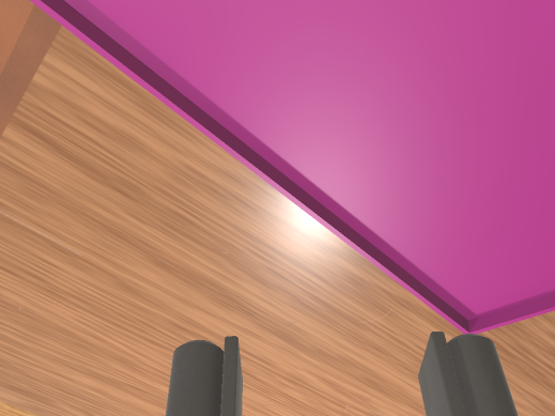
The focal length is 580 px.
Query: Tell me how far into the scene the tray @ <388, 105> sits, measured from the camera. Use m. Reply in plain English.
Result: The tray @ <388, 105> sits about 0.21 m away.
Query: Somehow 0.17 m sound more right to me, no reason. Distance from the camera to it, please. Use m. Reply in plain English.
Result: The depth is 0.21 m.
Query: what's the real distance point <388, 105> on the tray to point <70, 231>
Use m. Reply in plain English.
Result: Somewhere around 0.18 m.
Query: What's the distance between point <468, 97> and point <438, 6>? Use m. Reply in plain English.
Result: My estimate is 0.037 m.
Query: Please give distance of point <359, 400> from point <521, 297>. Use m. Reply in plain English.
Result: 0.162 m
